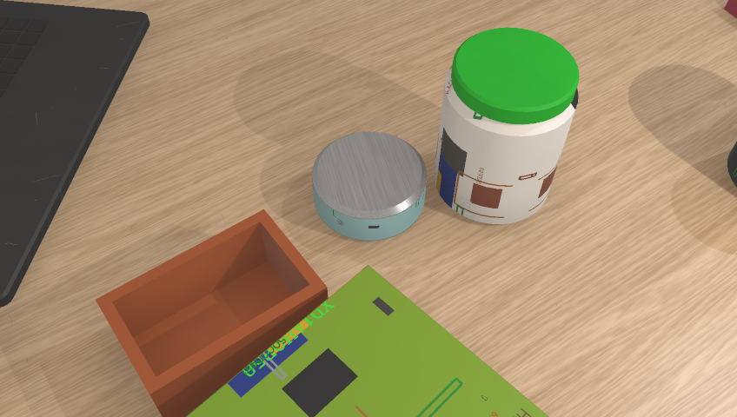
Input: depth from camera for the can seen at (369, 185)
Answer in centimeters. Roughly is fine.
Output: 51 cm.
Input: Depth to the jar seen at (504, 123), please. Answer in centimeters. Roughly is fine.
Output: 46 cm.
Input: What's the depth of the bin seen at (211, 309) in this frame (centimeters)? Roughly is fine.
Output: 49 cm.
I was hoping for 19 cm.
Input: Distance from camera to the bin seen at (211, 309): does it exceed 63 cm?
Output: No.
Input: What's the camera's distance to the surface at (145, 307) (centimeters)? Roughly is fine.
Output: 46 cm.
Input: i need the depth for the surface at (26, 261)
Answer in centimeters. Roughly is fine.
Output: 50 cm.
